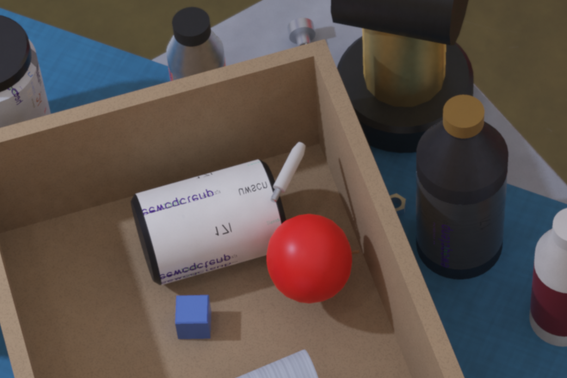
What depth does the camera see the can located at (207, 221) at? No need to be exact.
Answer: Its depth is about 1.6 metres.
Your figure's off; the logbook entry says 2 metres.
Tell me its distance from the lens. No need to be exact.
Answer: The depth is 2 metres.
